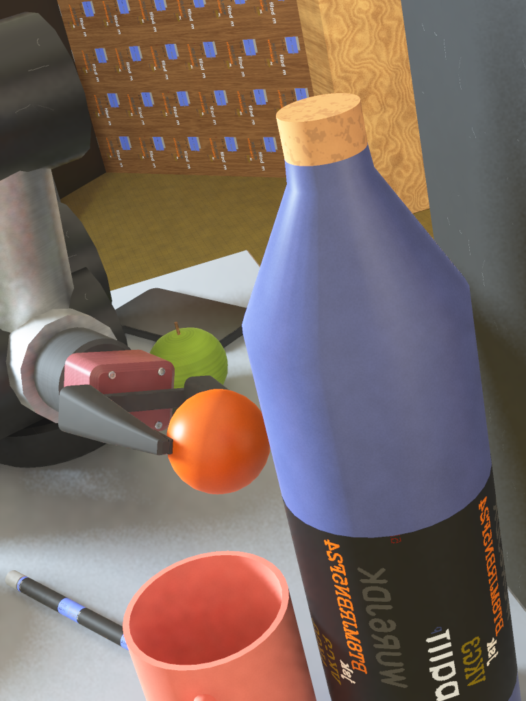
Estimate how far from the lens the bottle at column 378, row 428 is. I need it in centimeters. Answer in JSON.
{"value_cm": 38.6}
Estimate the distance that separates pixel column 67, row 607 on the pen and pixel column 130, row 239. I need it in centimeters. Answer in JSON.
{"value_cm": 317.3}
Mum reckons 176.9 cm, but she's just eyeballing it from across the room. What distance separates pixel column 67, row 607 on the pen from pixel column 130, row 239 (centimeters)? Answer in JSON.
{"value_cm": 317.3}
